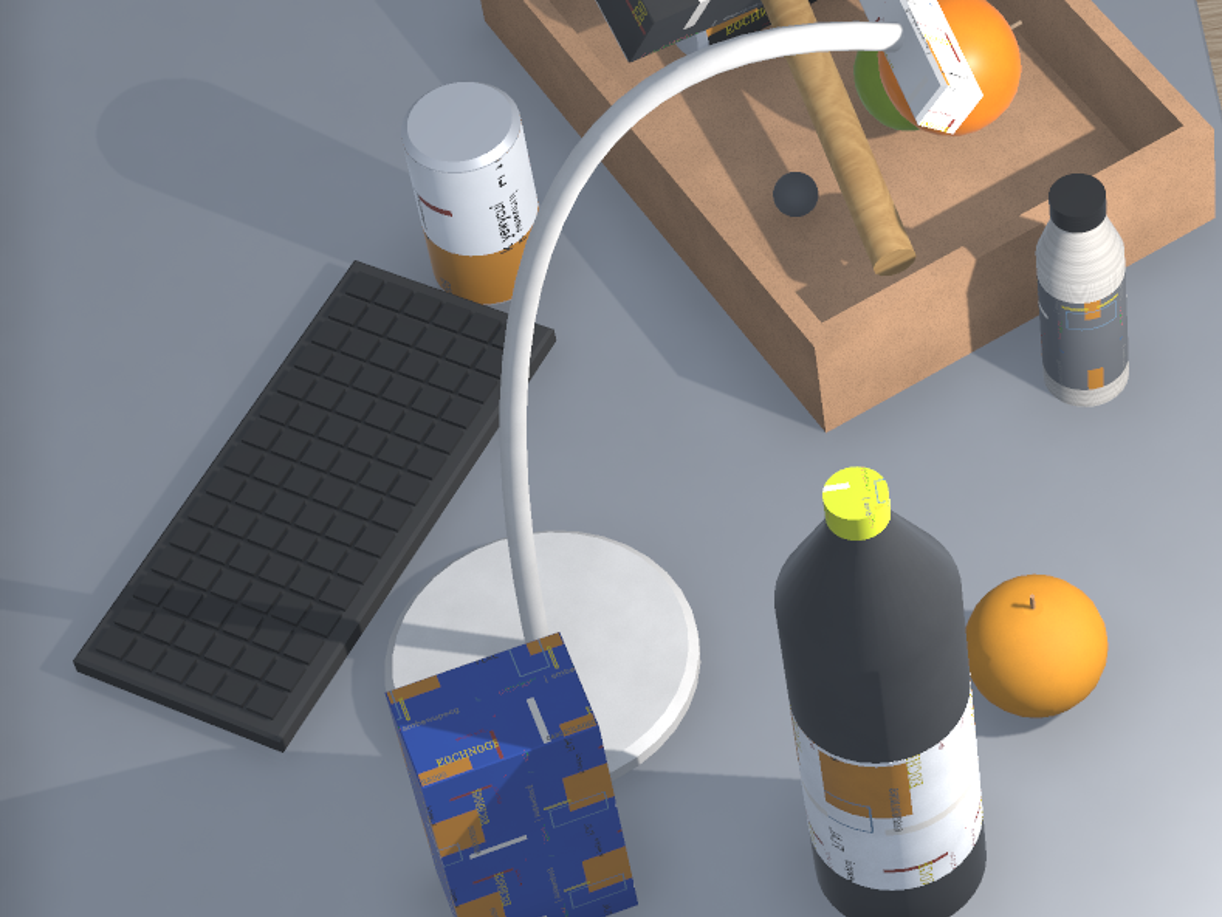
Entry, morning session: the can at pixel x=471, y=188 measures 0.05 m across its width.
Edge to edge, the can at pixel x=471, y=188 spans 0.05 m.
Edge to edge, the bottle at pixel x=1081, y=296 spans 0.04 m.
